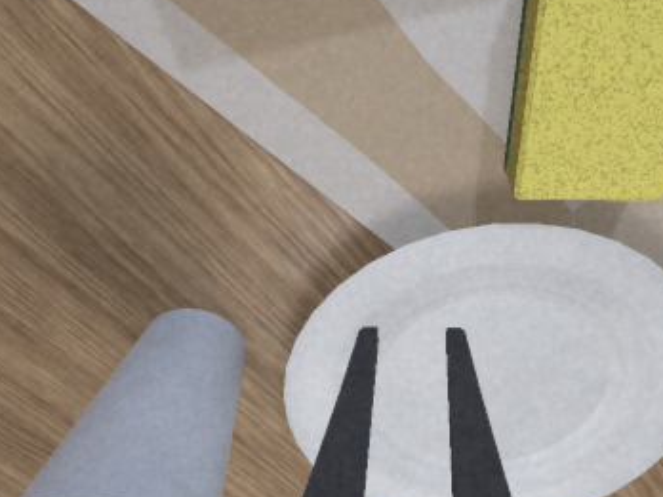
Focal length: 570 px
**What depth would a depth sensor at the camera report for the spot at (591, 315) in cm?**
The depth of the spot at (591, 315) is 26.3 cm.

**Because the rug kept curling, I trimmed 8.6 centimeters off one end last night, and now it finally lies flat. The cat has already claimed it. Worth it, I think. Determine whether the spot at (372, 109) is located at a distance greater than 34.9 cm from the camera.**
no

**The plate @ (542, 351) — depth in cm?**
The camera sees the plate @ (542, 351) at a depth of 28 cm.

